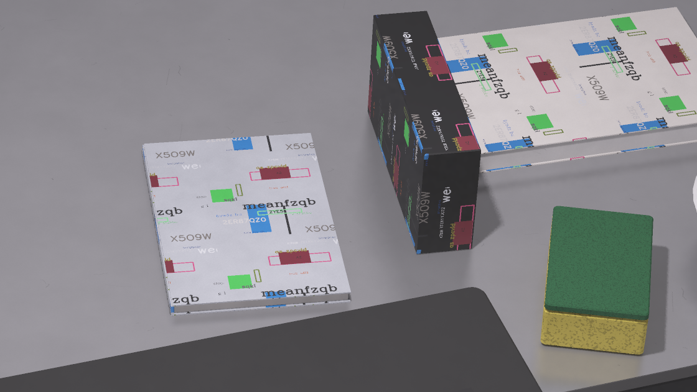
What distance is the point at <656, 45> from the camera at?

2.17 m

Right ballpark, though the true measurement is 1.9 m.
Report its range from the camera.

1.9 m

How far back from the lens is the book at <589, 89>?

1.86 m

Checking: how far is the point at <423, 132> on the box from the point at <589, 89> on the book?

0.19 m

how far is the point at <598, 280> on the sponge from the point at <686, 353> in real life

0.07 m

